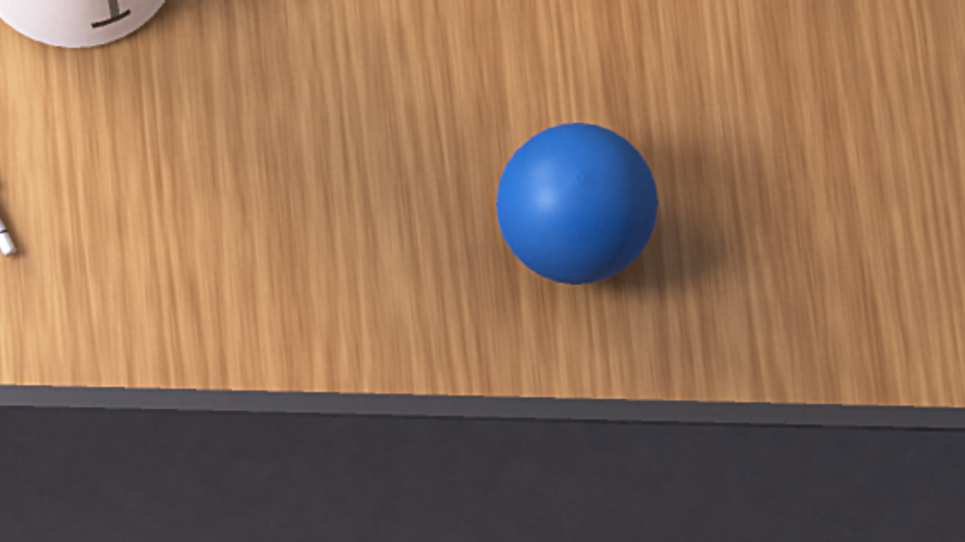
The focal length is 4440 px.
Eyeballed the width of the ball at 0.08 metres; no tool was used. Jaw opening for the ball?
Probably around 0.07 metres.
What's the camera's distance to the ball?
1.81 metres or so.
